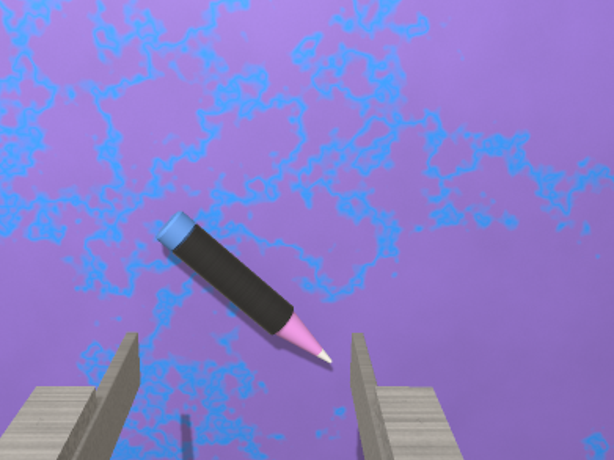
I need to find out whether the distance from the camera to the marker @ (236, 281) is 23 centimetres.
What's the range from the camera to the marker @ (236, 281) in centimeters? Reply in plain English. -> I'd say 22.8 cm.
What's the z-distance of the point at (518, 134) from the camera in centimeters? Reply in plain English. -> That's 23.1 cm.
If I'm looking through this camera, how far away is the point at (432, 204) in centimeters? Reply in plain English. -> Its depth is about 23.8 cm.
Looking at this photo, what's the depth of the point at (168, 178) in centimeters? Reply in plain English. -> 22.8 cm, roughly.
